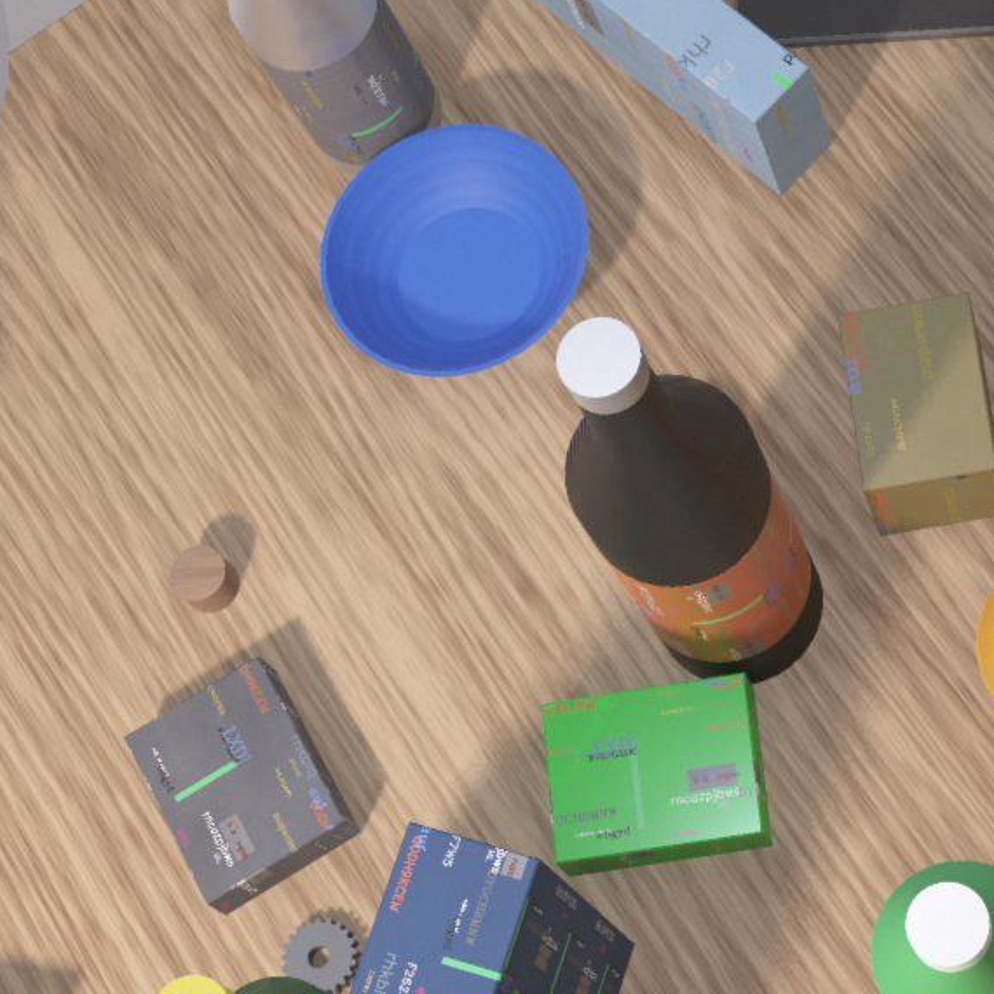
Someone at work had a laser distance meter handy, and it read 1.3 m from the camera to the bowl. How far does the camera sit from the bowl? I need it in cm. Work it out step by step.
Distance from the camera = 130.0 cm (given)
No estimate is needed, so the answer is 130.0 cm.
